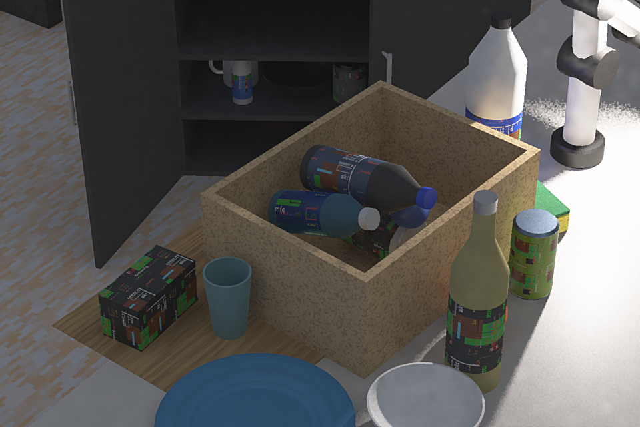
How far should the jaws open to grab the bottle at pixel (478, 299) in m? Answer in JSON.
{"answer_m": 0.07}
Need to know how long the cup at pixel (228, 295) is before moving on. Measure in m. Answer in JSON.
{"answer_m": 0.12}
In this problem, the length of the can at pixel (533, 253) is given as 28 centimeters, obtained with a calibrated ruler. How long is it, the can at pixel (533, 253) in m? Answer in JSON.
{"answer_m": 0.28}
